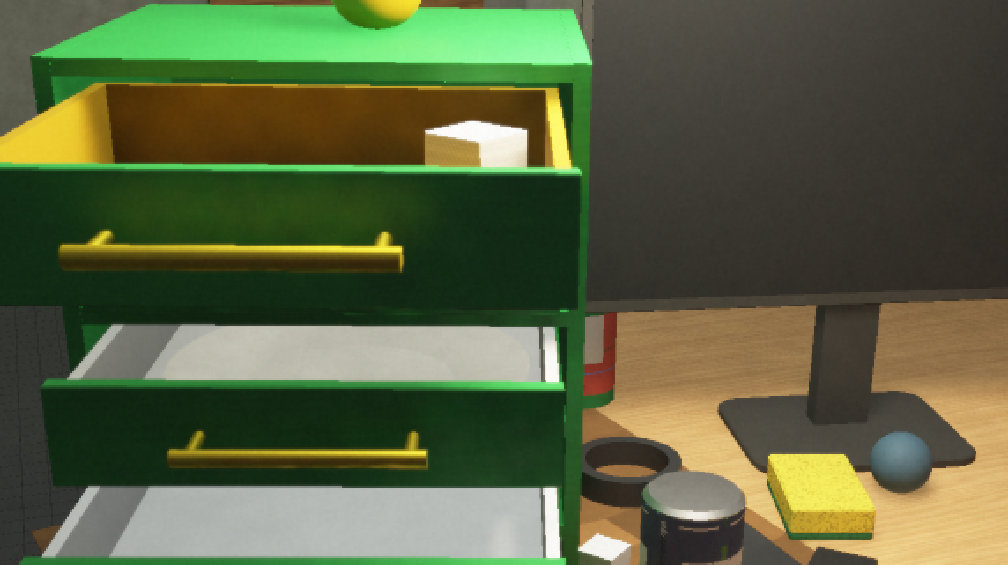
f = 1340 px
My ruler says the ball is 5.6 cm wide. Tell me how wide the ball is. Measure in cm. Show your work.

Physical size = 5.6 cm (as stated)
Answer: 5.6 cm
